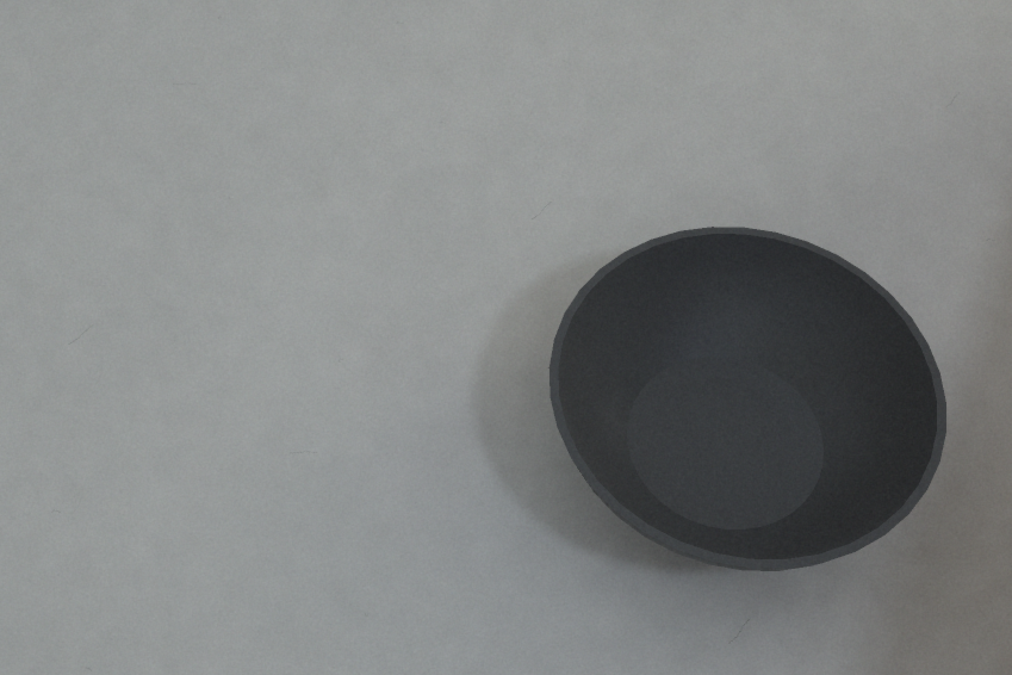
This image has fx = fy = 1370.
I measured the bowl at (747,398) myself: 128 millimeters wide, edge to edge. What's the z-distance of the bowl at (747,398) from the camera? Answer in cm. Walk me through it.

Physical span = 12.8 cm (from the question)
Opposite edges: (551, 398), (944, 398)
Span in pixels = 944 - 551 = 393 px
Depth = focal length · physical span / span in pixels = 1370 · 12.8 / 393 = 44.6 cm
